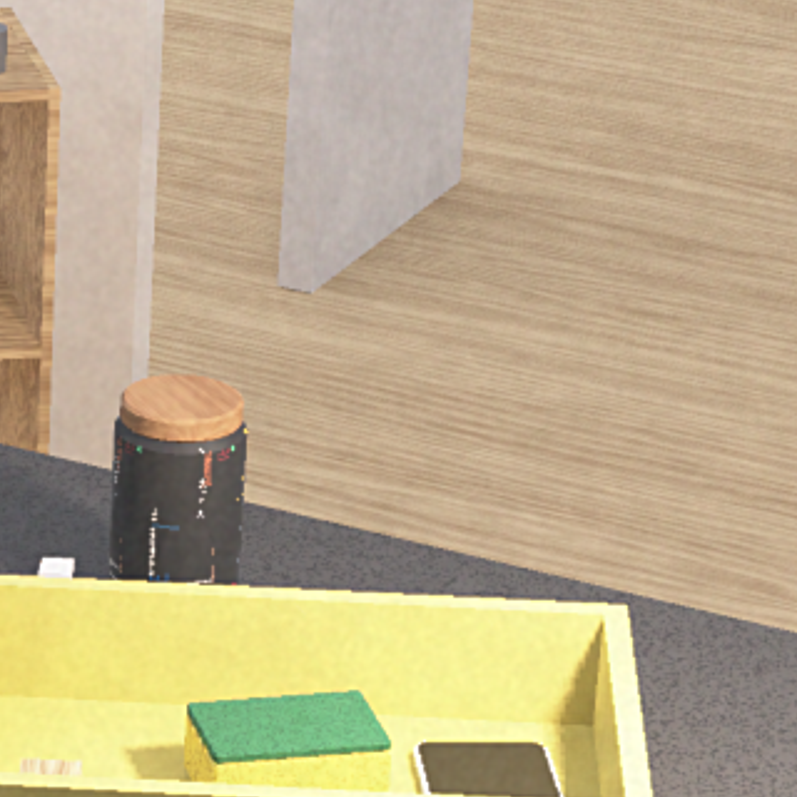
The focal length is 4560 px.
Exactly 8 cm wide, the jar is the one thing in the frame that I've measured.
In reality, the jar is 8 cm wide.
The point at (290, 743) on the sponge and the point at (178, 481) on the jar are 25 cm apart.
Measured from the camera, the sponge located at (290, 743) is 263 cm away.
